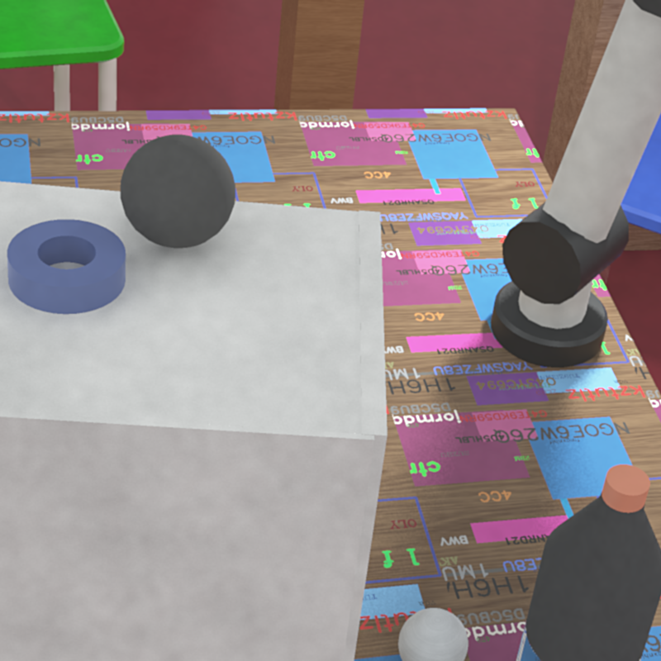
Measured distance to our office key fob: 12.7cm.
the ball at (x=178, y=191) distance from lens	90.6cm
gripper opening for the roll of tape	6.3cm
